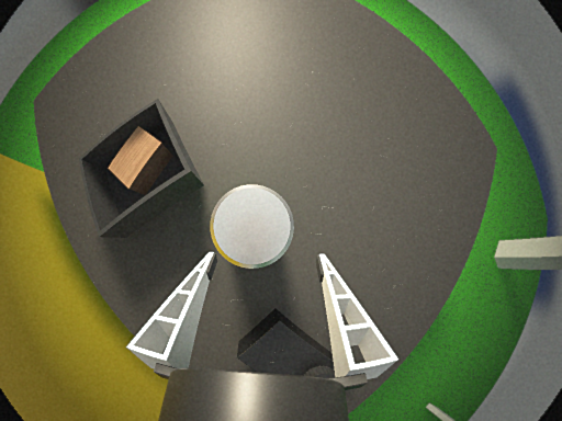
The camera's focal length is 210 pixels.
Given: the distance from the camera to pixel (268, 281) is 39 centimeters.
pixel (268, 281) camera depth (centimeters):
39
